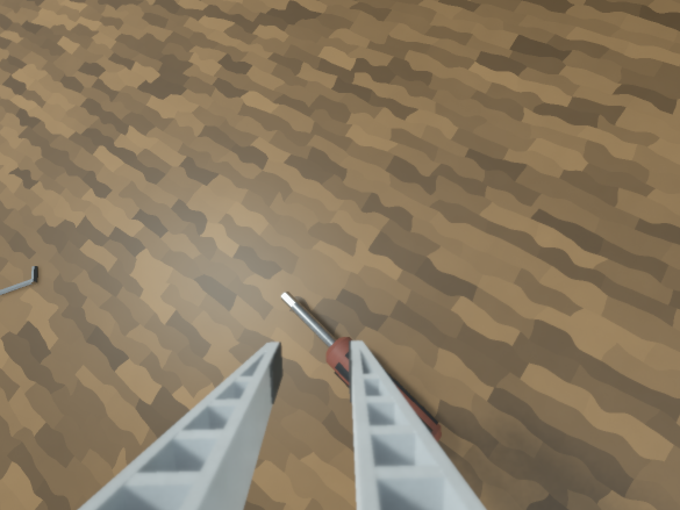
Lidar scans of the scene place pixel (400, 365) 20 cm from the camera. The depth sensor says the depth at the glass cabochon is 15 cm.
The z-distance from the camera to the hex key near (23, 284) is 28 cm.
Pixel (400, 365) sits 20 cm from the camera.
